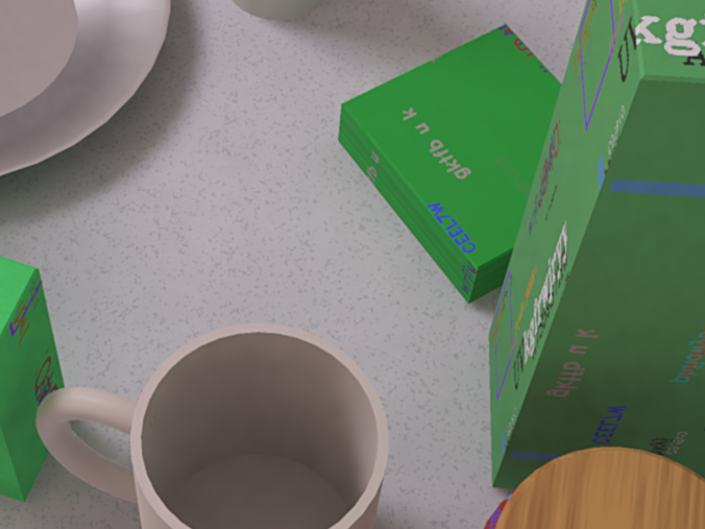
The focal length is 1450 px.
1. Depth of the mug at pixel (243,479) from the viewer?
The depth is 0.494 m.
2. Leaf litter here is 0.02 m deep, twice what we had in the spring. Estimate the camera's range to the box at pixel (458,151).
0.547 m from the camera.
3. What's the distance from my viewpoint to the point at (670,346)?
0.415 m, roughly.
